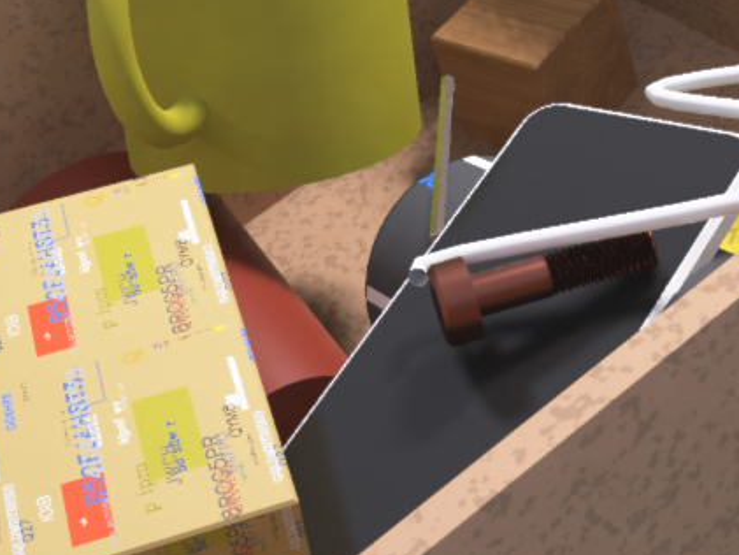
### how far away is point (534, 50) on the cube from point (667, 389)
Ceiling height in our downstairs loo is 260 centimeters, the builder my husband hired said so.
~27.9 centimeters

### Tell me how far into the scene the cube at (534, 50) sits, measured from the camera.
~53.8 centimeters

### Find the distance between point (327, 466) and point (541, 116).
~11 centimeters

